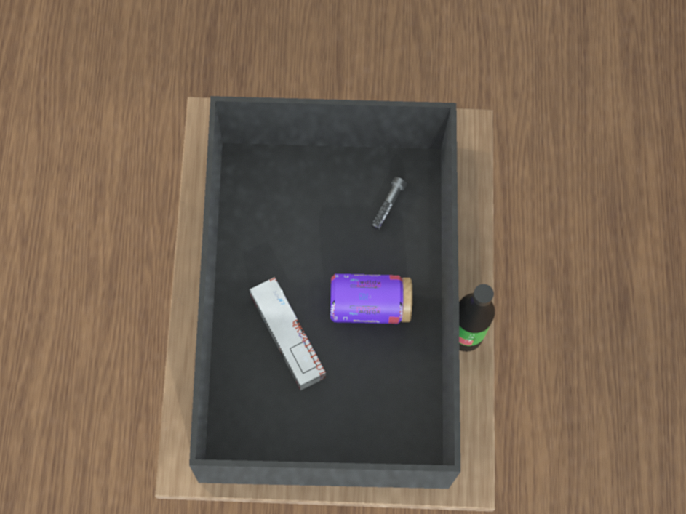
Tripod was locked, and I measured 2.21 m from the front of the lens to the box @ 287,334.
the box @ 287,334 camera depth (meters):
2.21
